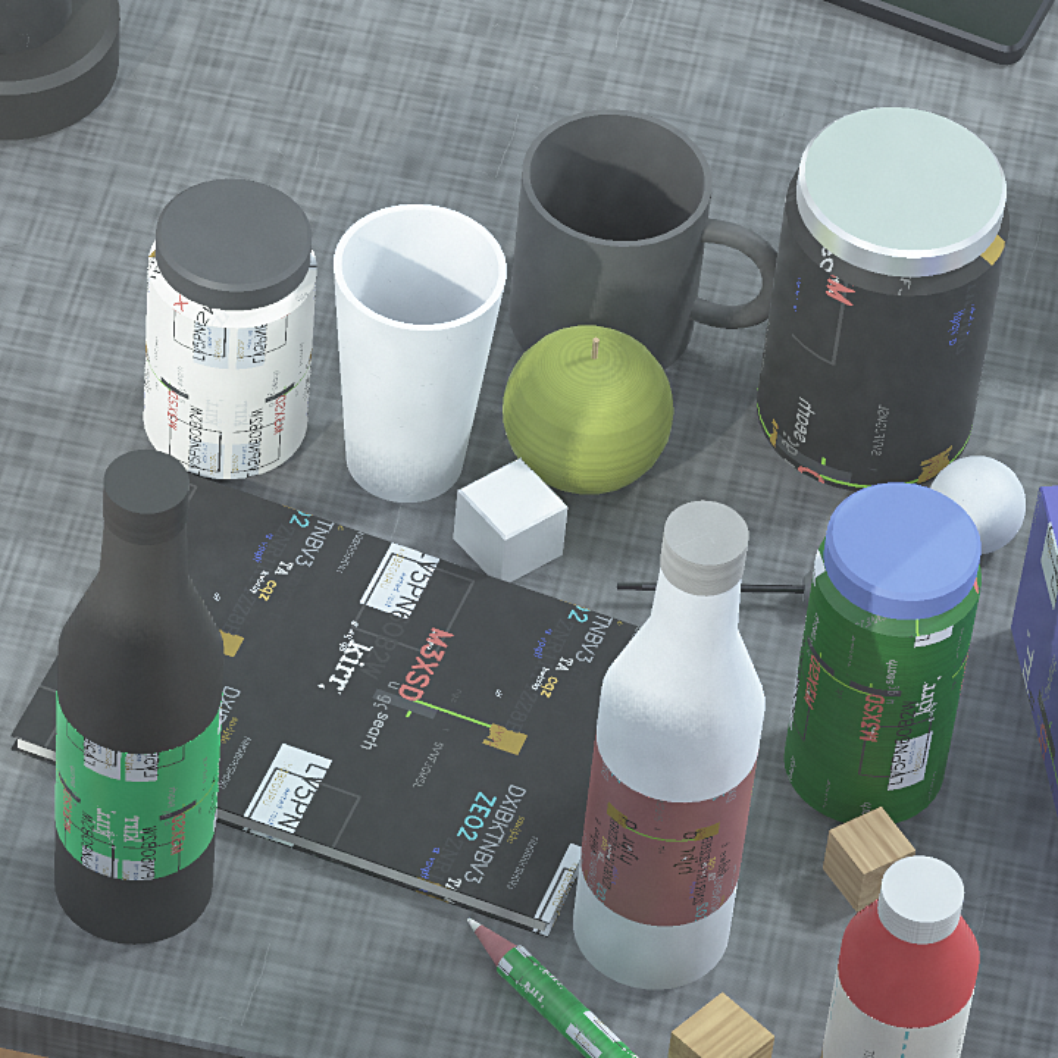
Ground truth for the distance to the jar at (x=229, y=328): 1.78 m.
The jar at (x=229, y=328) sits 1.78 m from the camera.
